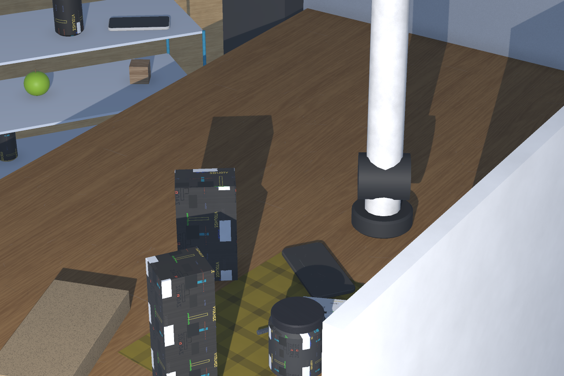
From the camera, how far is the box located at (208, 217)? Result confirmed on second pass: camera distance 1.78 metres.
1.78 metres
